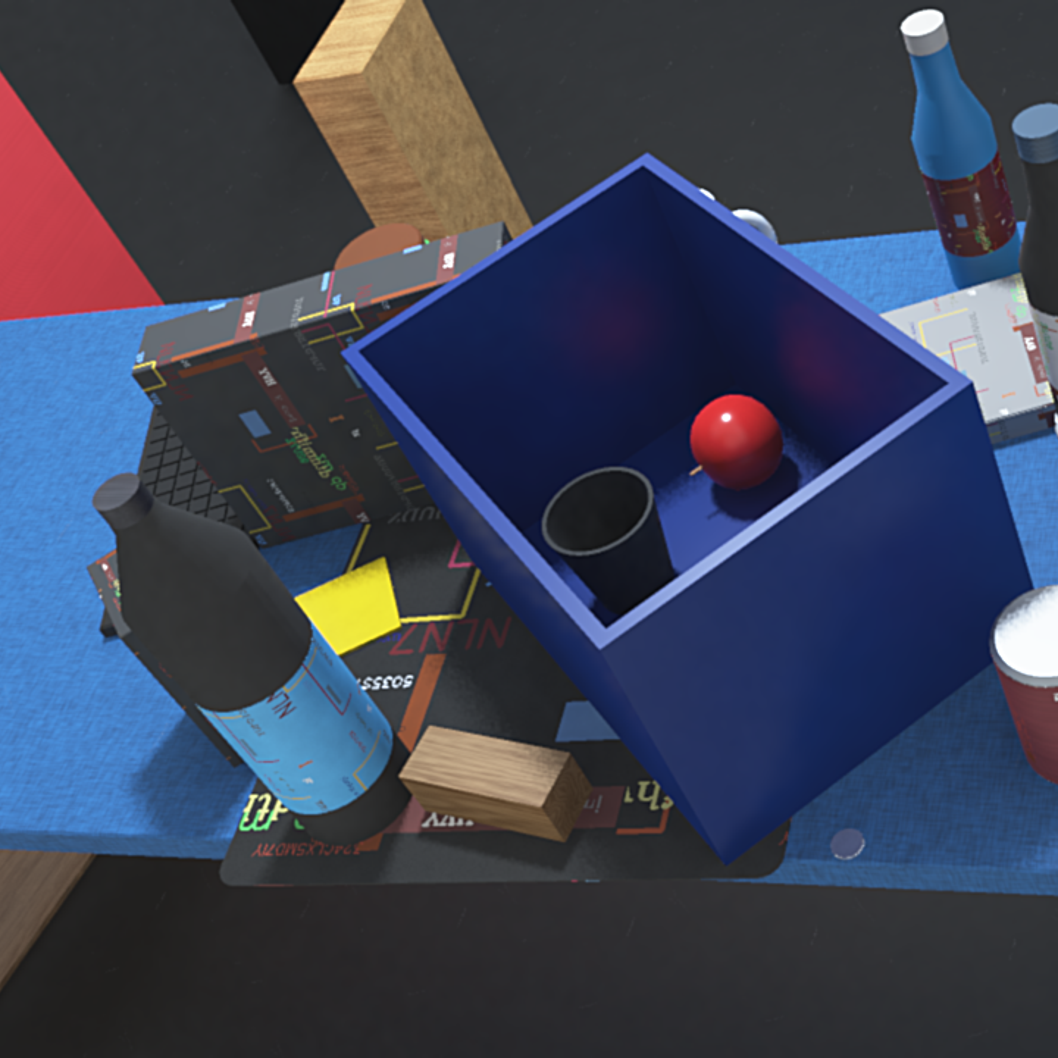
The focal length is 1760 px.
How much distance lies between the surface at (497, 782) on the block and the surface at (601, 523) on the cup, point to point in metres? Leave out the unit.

0.223

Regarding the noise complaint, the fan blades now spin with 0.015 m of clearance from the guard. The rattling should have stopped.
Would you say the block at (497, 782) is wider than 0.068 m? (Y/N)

N.

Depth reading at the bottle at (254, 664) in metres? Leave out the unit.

1.077

